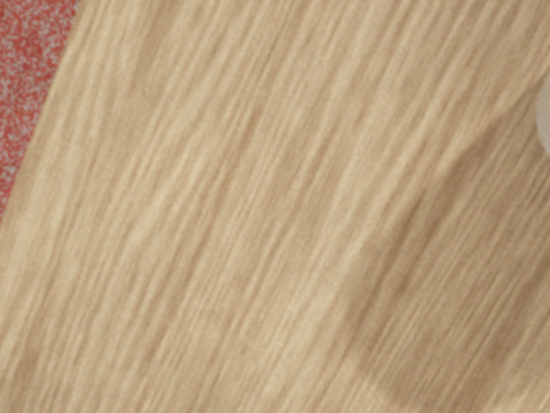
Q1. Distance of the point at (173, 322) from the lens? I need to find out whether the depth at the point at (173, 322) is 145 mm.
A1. Approx. 168 mm.

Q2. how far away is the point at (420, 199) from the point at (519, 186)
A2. Approx. 33 mm.

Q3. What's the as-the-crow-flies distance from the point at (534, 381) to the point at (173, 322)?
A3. Approx. 132 mm.

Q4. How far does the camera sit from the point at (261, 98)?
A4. Approx. 165 mm.

